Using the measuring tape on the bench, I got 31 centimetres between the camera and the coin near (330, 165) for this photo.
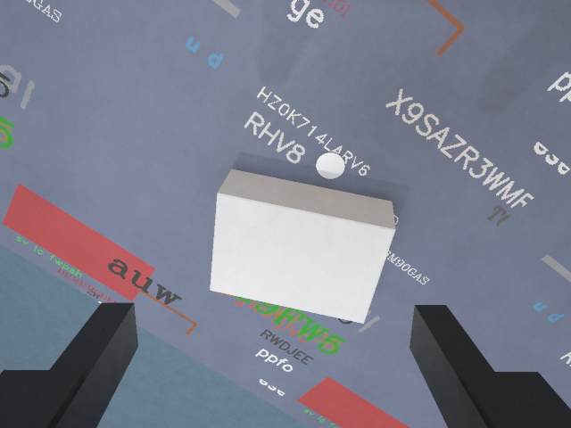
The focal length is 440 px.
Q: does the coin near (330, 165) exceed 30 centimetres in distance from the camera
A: yes
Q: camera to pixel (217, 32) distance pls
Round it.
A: 28 centimetres
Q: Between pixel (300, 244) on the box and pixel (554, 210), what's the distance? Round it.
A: 18 centimetres
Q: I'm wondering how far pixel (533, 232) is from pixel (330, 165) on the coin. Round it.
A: 16 centimetres
